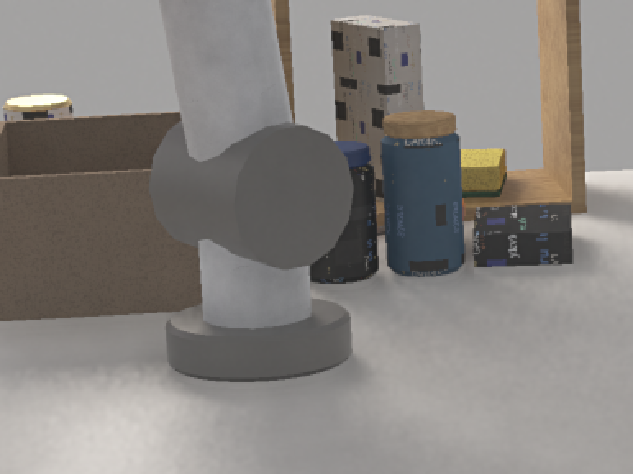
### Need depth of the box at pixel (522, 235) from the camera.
2.64m

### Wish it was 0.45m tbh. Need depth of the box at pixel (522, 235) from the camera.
2.64m

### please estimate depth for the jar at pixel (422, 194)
2.61m

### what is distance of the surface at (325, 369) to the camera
2.32m

